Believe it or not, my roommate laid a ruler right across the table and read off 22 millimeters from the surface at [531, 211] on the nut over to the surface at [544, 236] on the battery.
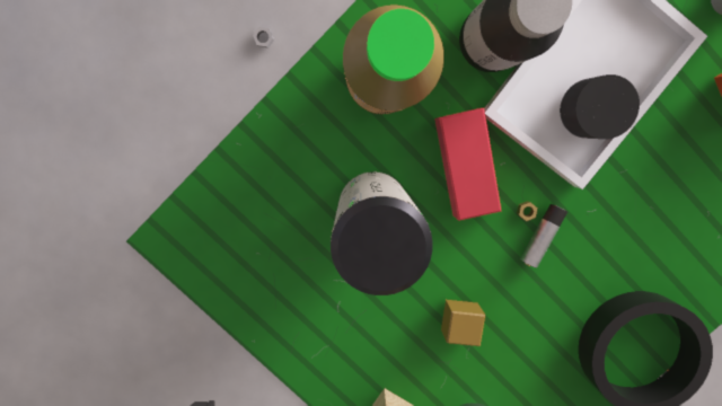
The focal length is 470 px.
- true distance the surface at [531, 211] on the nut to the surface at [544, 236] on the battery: 22 millimeters
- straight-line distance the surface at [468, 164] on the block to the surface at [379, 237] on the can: 137 millimeters
